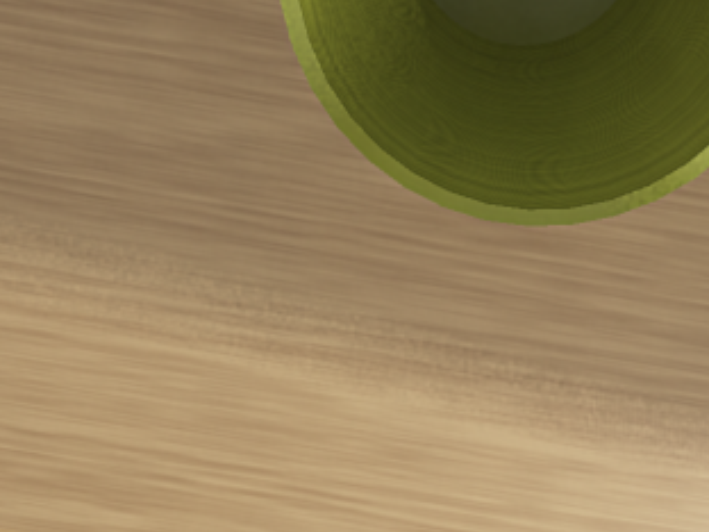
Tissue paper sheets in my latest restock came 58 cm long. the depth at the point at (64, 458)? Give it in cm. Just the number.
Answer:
35
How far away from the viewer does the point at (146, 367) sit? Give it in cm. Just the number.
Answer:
33.8
